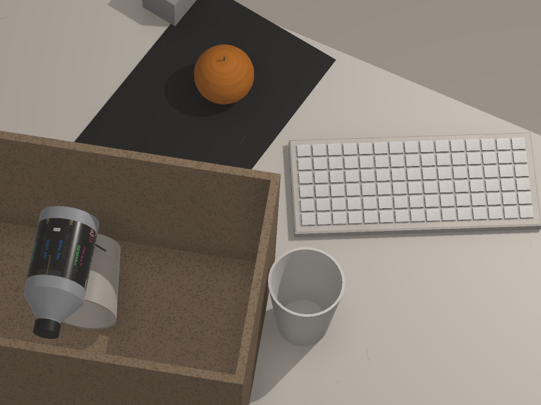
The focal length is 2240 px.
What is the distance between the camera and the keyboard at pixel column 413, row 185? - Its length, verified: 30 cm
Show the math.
Real size = 30.0 cm (from the question)
Opposite edges: (291, 188), (536, 180)
Apparent size = sqrt((536 - 291)^2 + (188 - 180)^2) = 245 px
Distance = focal length * real size / apparent size = 2240 * 30.0 / 245 = 274.3 cm
